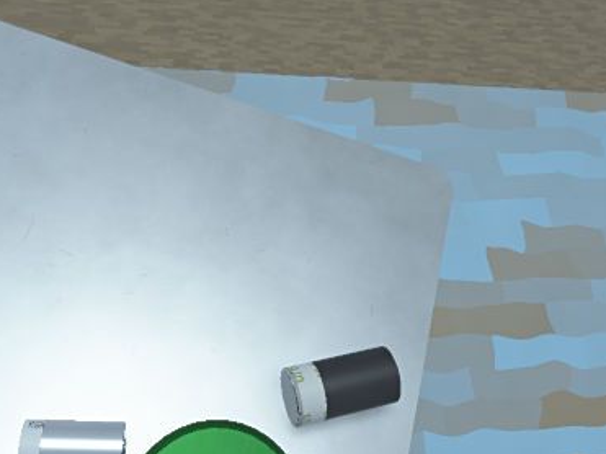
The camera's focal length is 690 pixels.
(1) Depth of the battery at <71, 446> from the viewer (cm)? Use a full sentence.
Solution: The distance from the camera to the battery at <71, 446> is 34 centimeters.
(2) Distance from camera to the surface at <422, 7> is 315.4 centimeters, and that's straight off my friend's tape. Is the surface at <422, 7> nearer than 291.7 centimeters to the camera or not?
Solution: no
